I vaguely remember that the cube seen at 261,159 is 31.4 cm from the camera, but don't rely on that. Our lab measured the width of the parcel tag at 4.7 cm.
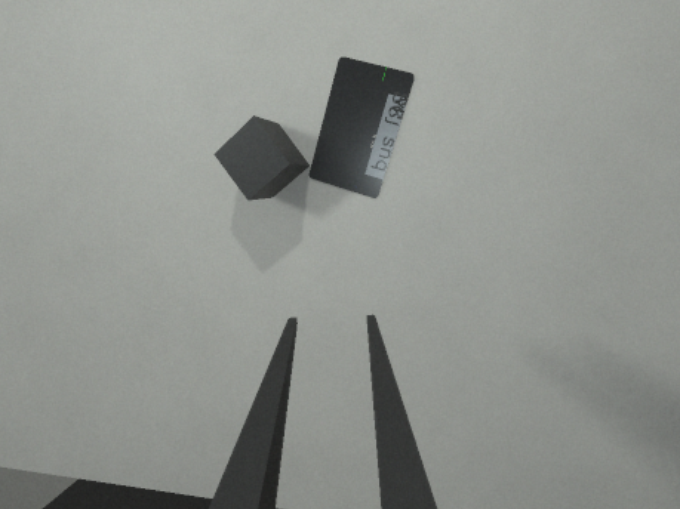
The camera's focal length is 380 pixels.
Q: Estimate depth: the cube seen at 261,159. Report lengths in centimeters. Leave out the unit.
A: 24.4
